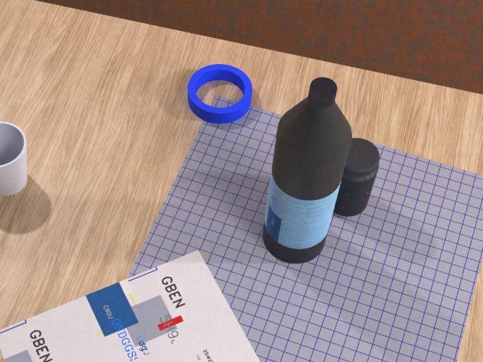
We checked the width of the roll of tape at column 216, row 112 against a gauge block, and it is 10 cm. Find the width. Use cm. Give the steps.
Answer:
True size = 10.0 cm (given)
No estimate is needed, so the answer is 10.0 cm.
